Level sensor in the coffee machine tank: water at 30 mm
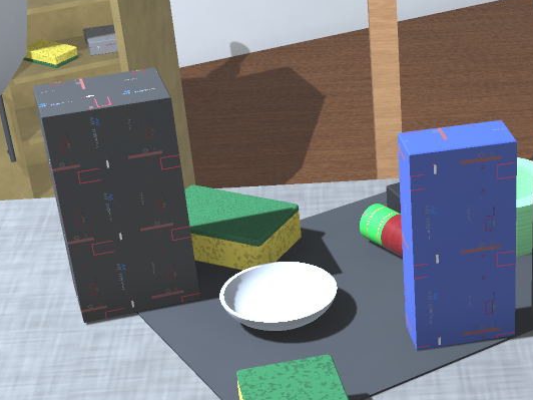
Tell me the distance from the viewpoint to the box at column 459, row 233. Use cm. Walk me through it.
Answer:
Physical size: about 17.1 cm
Endpoints: (456, 126), (465, 341)
Size in pixels = sqrt((465 - 456)^2 + (341 - 126)^2) = 215 px
Focal length: about 1320 px
Depth = focal length * physical size / size in pixels = 1320 * 17.1 / 215 = 105.0 cm
